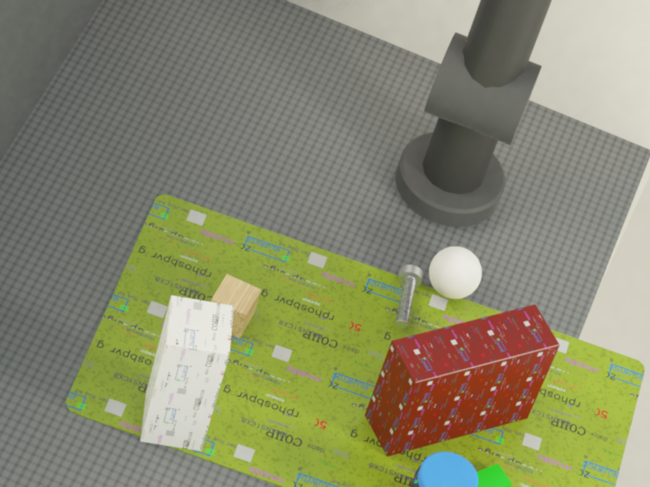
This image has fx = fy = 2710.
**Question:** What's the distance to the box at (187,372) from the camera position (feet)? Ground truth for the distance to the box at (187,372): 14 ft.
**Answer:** 14 ft

